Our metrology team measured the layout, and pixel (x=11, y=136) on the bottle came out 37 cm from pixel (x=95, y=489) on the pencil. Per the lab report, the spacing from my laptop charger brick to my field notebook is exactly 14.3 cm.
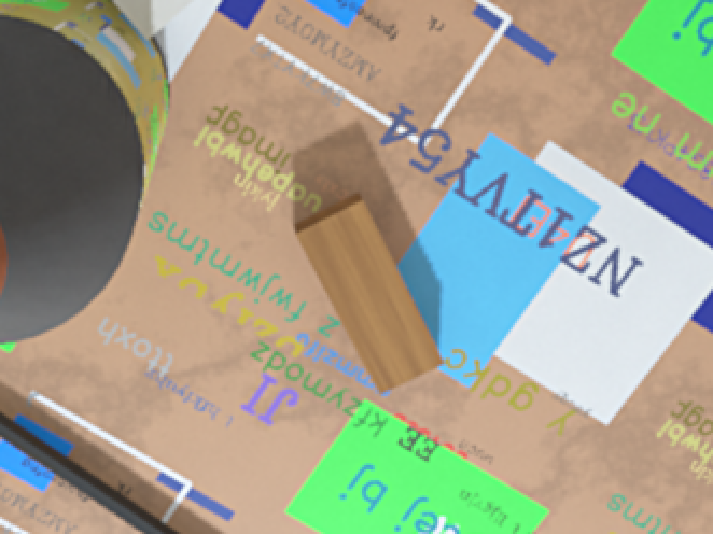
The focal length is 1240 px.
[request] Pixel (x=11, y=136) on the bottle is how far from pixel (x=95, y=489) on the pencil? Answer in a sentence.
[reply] I get 37 cm.
